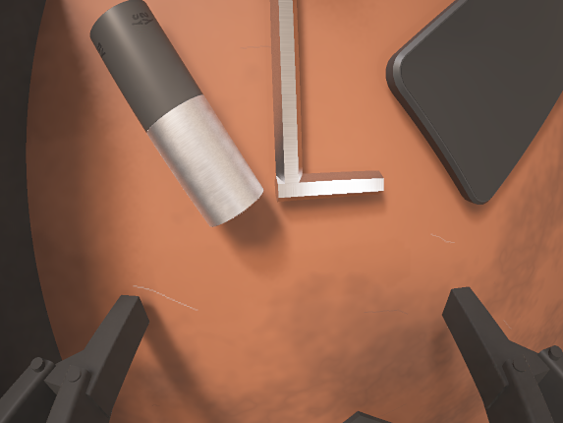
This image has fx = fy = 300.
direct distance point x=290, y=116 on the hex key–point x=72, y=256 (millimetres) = 87
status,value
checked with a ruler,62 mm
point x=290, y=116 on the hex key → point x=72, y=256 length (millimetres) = 62
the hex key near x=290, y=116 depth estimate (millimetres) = 59
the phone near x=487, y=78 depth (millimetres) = 62
